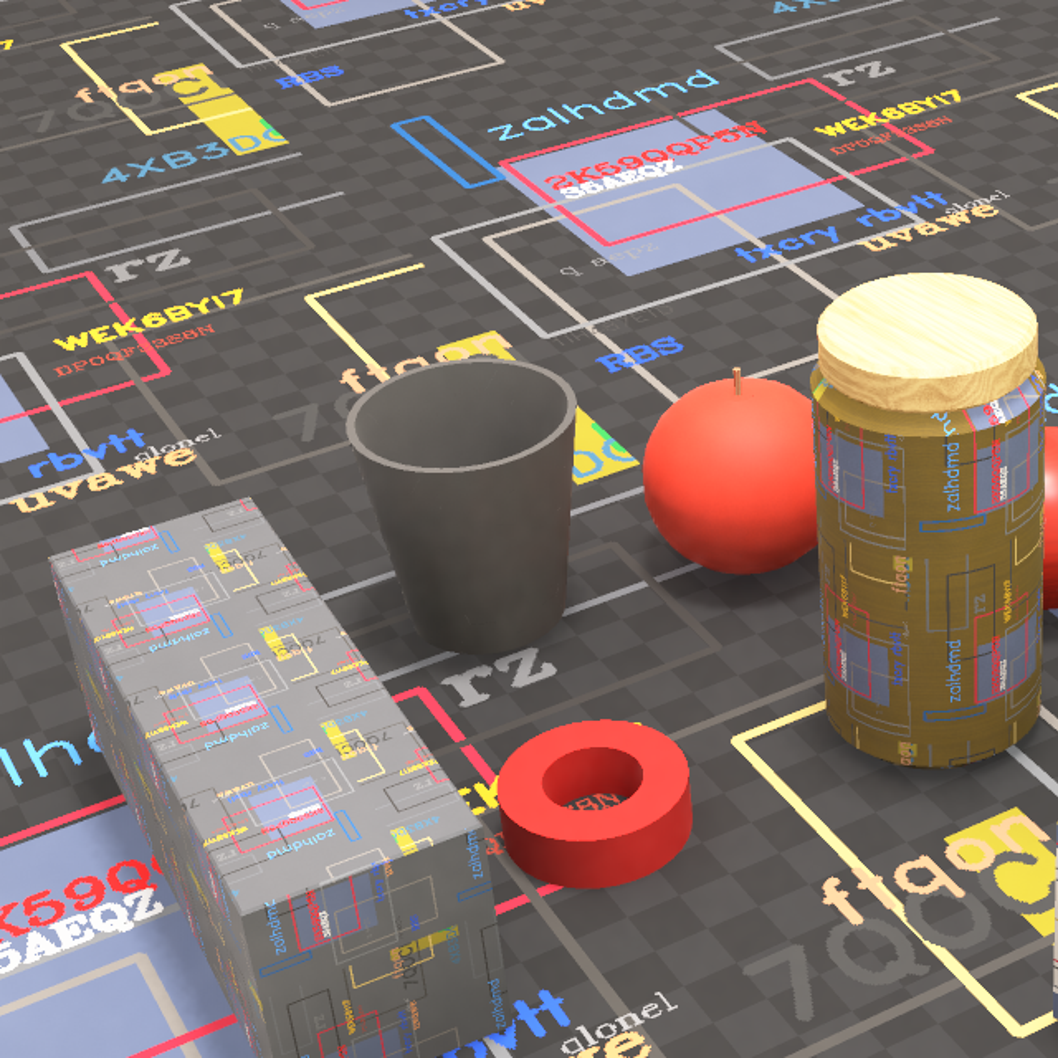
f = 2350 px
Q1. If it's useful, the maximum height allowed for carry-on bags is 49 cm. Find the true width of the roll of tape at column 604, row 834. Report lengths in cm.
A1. about 5.8 cm

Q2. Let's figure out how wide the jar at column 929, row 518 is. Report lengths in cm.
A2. about 7 cm

